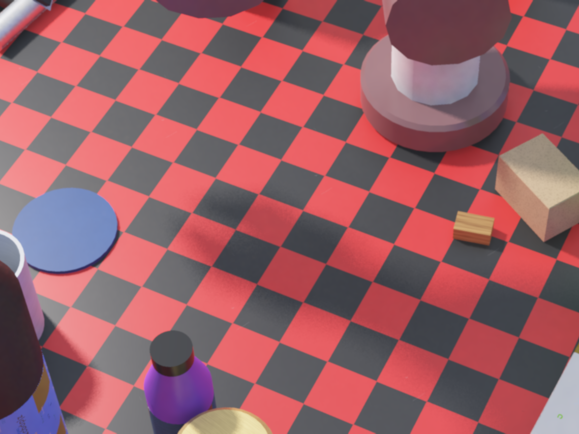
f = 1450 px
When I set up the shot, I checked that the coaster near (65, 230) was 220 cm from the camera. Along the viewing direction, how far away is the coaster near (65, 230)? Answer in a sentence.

That's 220 cm.

